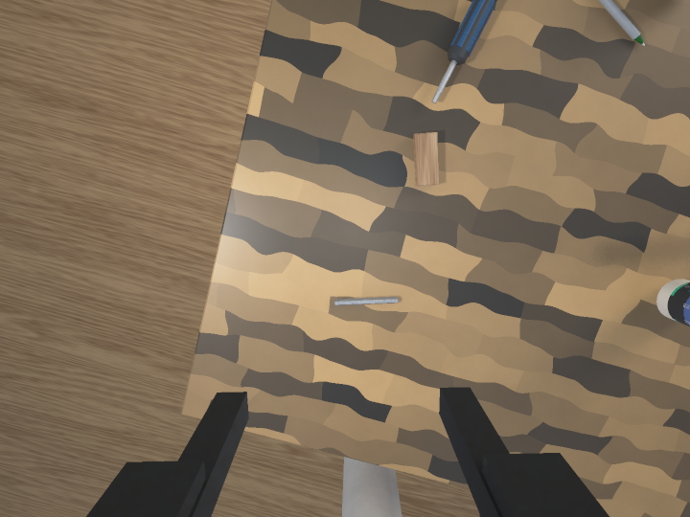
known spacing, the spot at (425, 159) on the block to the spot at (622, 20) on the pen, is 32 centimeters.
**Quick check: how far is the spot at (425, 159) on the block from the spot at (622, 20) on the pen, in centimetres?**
32

